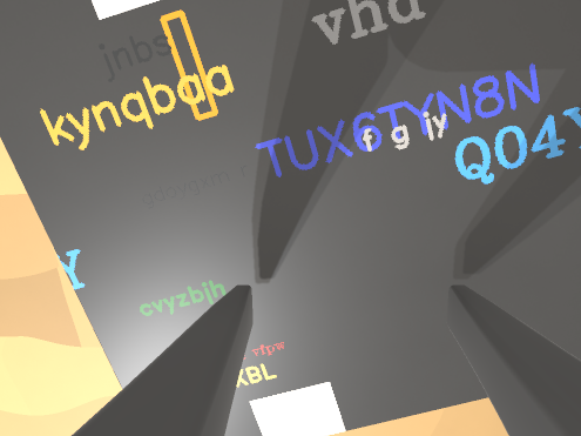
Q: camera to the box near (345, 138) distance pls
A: Approximately 5.4 in
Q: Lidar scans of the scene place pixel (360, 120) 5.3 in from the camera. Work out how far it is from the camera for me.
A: 5.3 in
